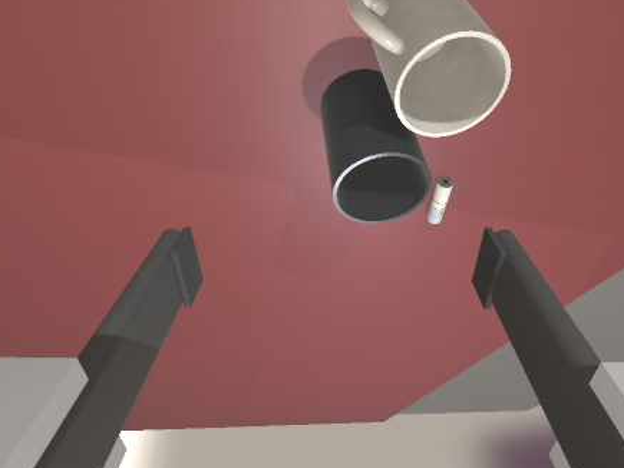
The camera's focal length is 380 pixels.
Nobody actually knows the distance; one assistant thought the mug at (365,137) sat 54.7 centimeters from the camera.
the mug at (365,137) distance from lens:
27.4 centimeters
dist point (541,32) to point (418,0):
14.4 centimeters
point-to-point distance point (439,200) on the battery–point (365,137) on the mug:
20.7 centimeters
